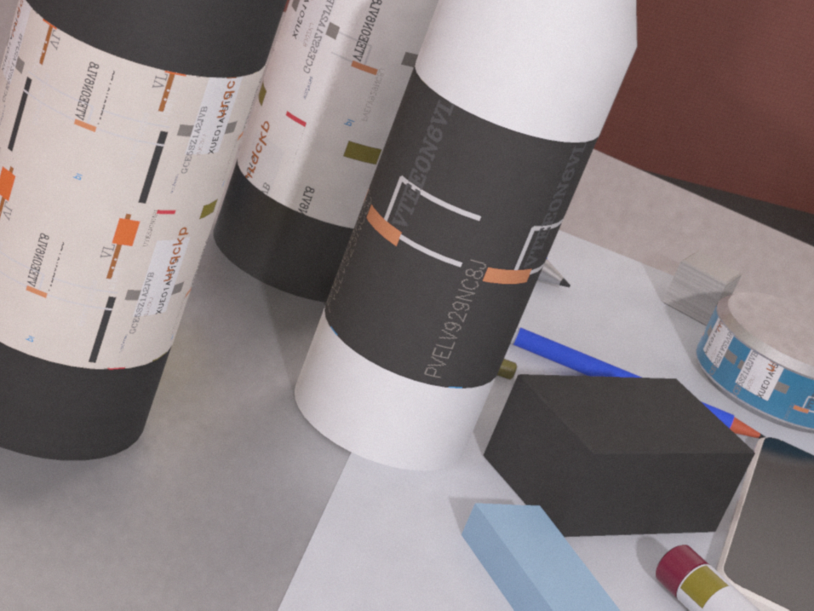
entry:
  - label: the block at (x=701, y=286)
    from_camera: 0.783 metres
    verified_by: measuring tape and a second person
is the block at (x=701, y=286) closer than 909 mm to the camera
yes
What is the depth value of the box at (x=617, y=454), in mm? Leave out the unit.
574
